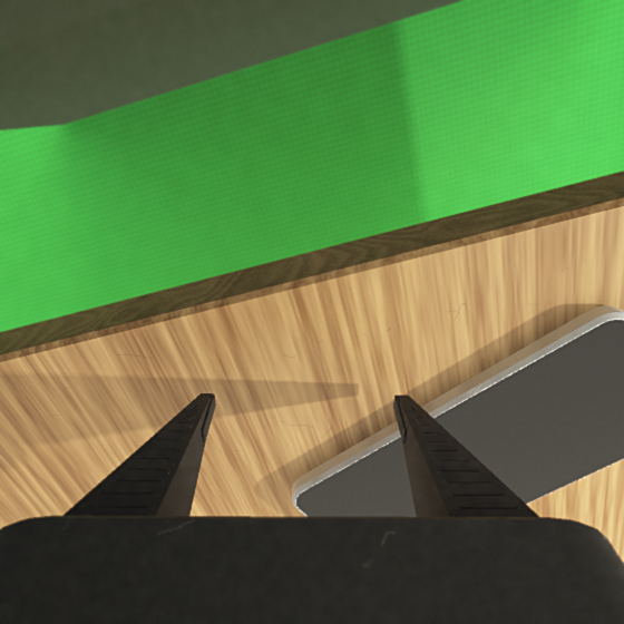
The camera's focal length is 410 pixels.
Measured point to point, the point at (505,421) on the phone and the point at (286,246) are 94.1 cm apart.
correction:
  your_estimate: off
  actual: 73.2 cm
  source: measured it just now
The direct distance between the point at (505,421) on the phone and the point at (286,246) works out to 73.2 cm.
